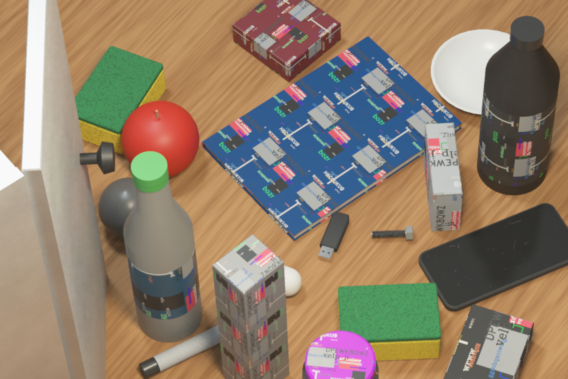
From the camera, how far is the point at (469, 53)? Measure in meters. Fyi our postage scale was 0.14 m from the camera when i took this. 1.97 m
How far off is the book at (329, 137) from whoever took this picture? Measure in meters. 1.91 m
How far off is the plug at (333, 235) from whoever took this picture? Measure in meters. 1.84 m
